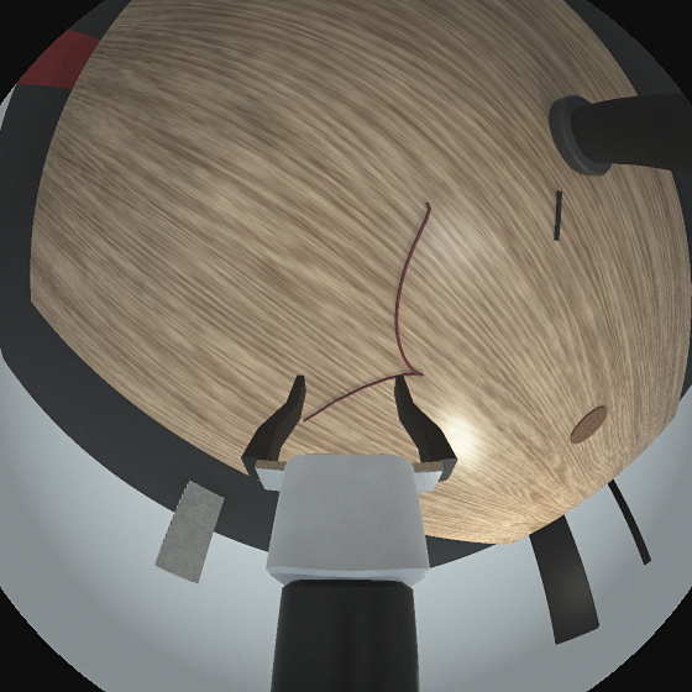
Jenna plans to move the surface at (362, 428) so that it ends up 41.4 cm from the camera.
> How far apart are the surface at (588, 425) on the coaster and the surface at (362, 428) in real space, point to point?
Approximately 44.7 cm.
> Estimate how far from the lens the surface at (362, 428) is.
Estimated at 32.7 cm.
